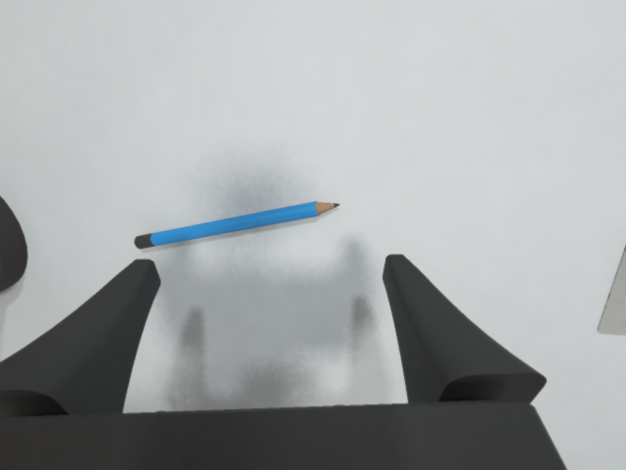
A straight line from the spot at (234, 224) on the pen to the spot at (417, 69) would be 11.2 cm long.
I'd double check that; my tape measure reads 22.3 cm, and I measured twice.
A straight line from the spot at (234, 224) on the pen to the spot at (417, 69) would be 22.3 cm long.
